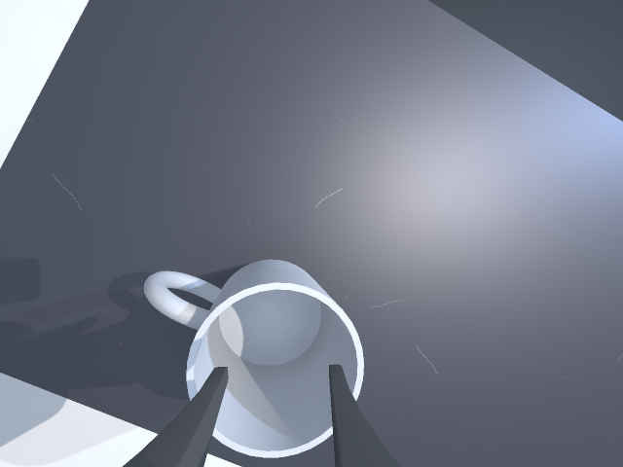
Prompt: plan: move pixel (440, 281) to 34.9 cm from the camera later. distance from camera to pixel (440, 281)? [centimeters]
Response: about 28.5 cm

